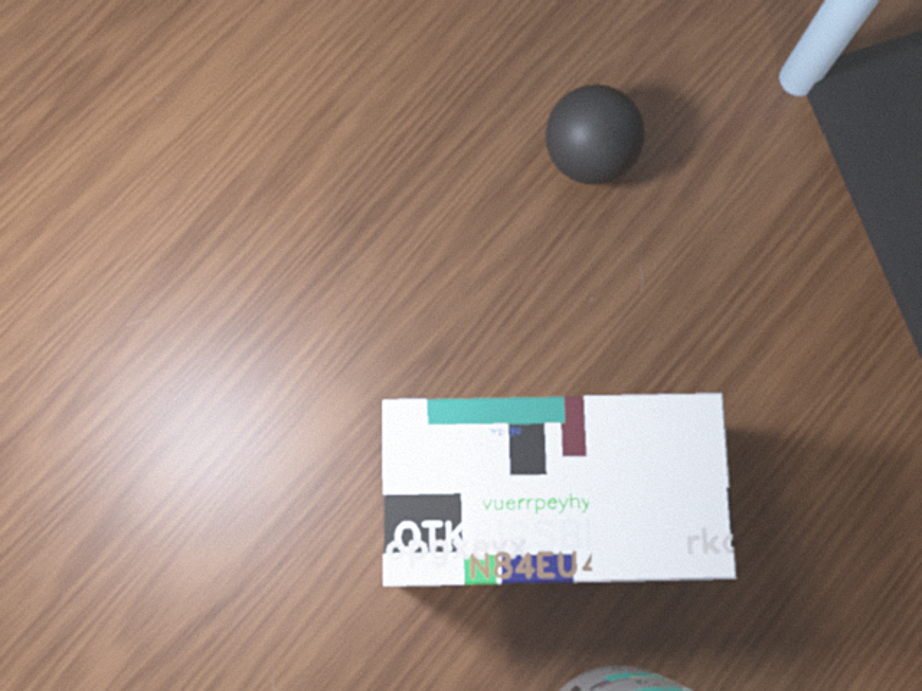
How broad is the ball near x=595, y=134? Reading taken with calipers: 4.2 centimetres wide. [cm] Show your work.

Actual size = 4.2 cm (from the question)
So the width is 4.2 cm.
